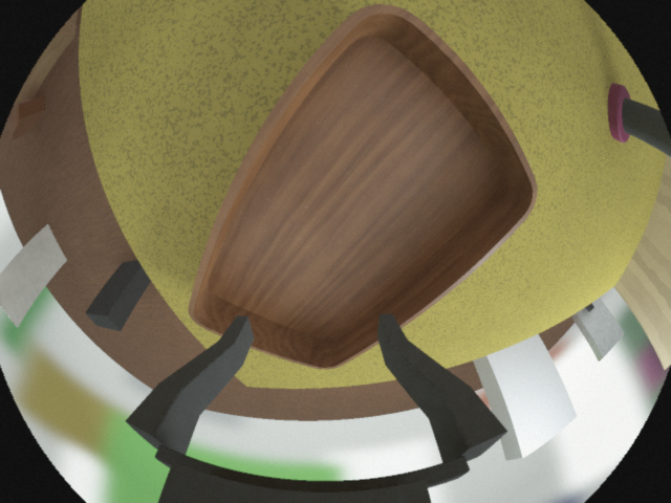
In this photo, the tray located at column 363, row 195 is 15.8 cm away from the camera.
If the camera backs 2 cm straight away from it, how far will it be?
17.8 cm.

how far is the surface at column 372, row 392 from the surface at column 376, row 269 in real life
272 cm.

